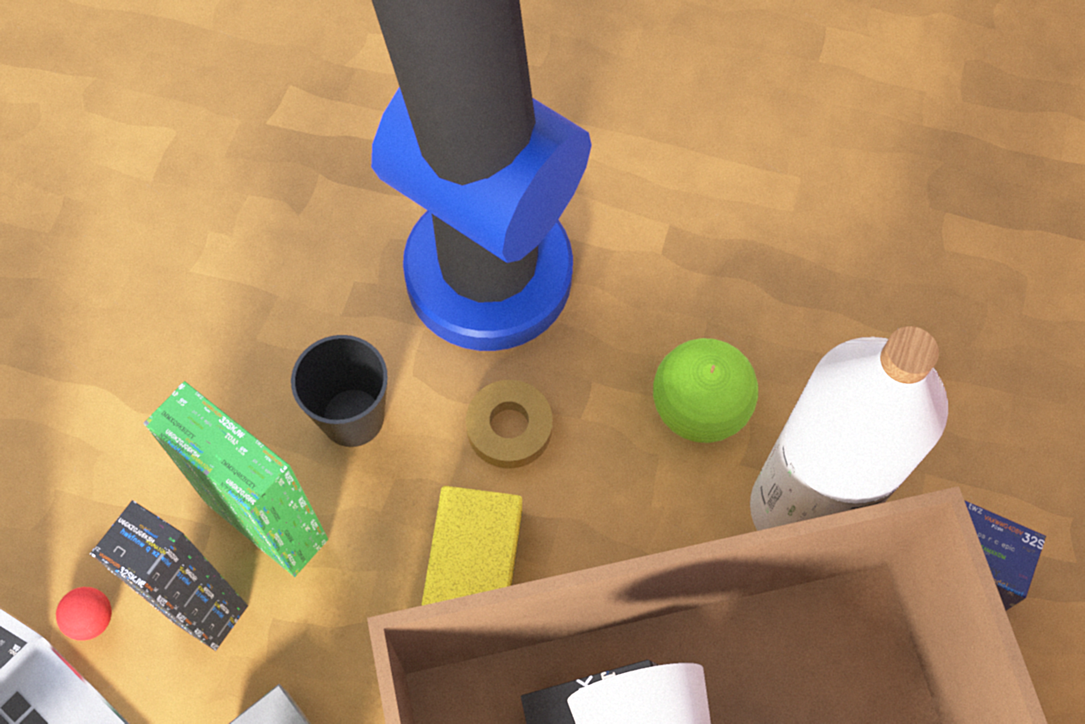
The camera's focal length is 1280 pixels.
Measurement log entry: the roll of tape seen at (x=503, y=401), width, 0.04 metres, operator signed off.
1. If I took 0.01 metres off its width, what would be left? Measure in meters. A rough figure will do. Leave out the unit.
0.03
